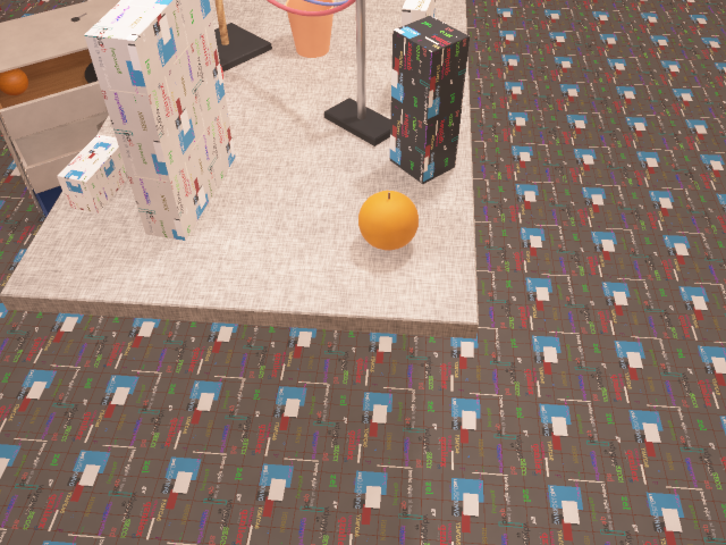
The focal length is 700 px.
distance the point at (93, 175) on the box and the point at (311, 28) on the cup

487mm.

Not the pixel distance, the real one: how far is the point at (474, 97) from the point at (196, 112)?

1872mm.

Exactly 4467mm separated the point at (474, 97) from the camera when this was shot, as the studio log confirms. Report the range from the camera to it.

4467mm.

